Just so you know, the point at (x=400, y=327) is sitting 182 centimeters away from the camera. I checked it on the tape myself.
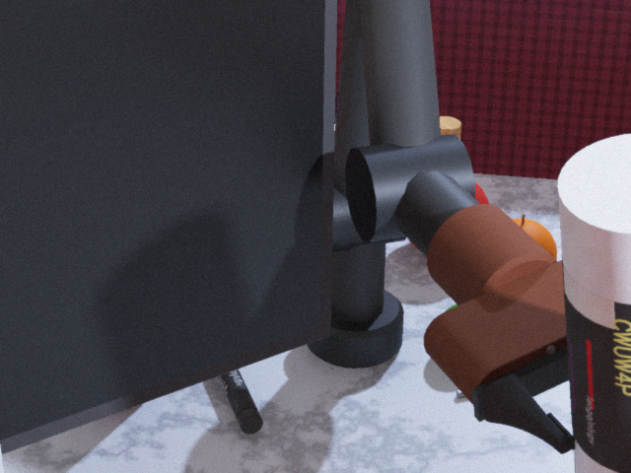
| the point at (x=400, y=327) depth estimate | 182 centimeters |
